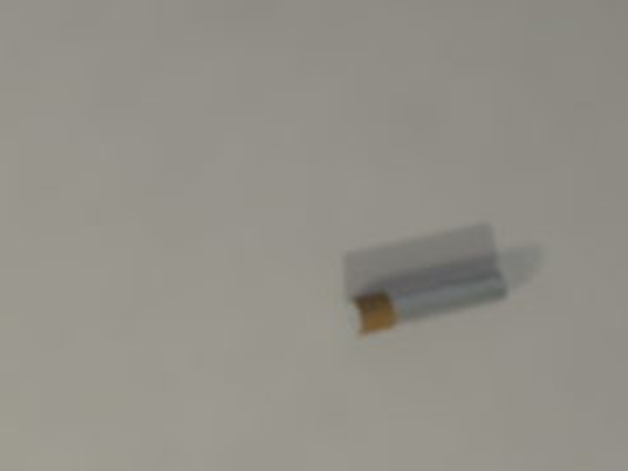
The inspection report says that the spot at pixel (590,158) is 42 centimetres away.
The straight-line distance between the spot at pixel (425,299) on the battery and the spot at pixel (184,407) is 7 centimetres.
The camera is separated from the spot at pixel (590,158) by 42 centimetres.
